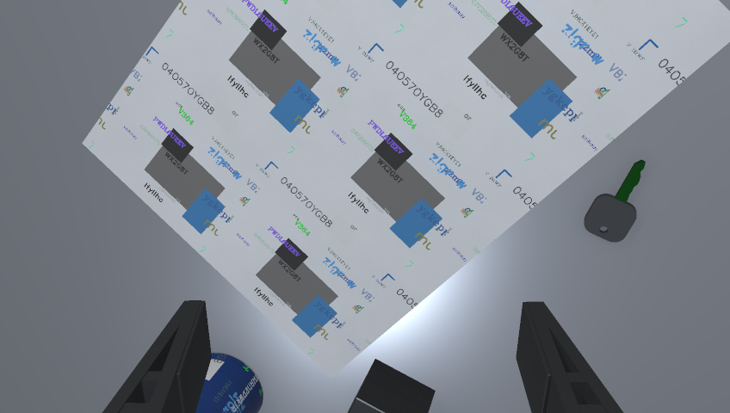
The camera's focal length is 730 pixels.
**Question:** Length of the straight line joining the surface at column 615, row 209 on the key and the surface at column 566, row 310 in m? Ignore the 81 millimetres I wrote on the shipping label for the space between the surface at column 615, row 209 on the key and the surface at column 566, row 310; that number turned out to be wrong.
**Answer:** ~0.065 meters

